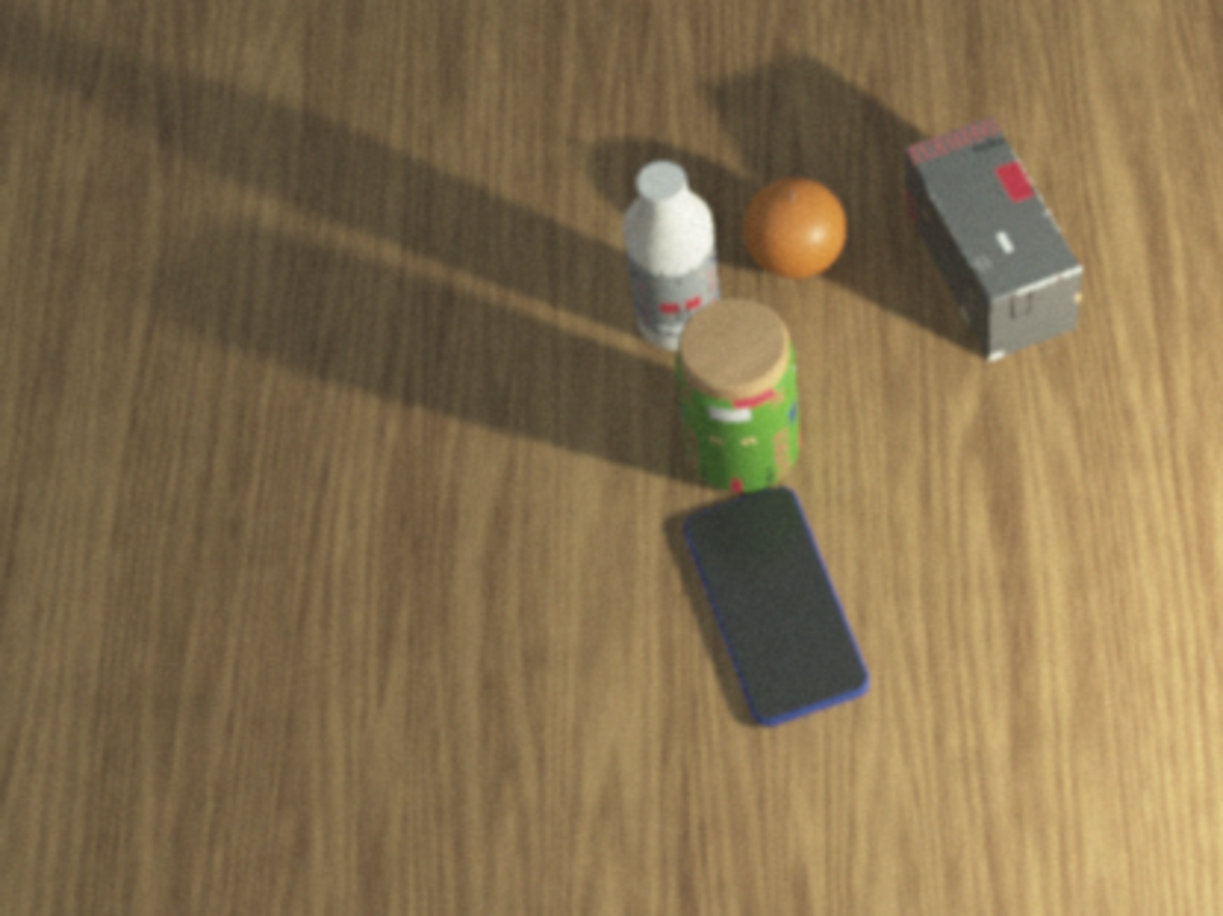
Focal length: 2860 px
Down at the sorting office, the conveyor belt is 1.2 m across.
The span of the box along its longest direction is 0.15 m.
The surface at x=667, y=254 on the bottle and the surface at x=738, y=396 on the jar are 0.12 m apart.
